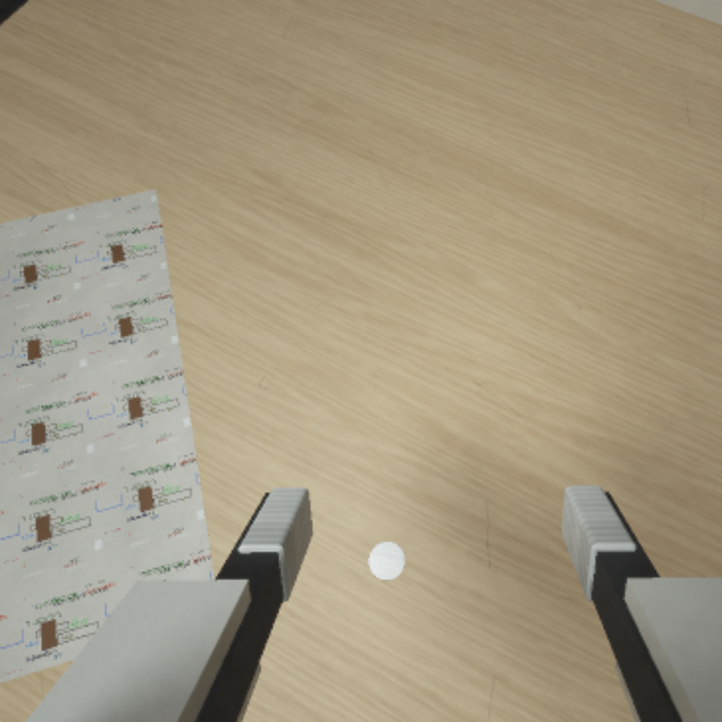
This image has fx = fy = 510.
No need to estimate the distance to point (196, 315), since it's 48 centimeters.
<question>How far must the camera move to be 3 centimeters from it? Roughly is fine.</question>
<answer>45 centimeters</answer>
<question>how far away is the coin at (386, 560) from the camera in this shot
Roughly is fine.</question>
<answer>38 centimeters</answer>
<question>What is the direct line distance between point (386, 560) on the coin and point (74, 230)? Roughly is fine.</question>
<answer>42 centimeters</answer>
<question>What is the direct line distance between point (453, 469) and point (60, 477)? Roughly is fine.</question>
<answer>31 centimeters</answer>
